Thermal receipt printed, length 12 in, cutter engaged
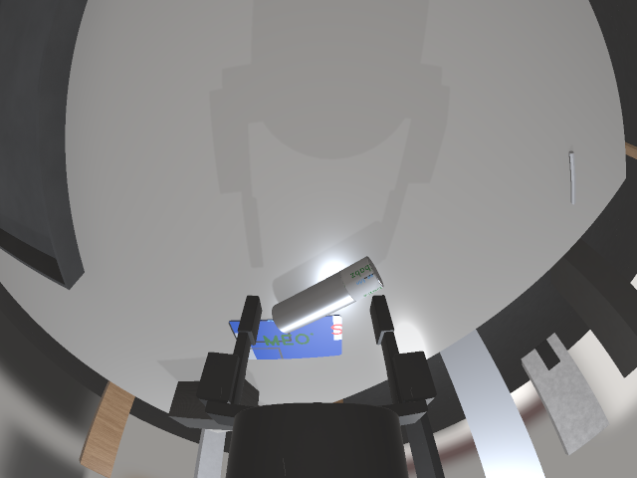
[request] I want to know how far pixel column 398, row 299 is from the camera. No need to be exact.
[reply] approximately 7 in
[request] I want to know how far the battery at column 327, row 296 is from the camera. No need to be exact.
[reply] approximately 6 in
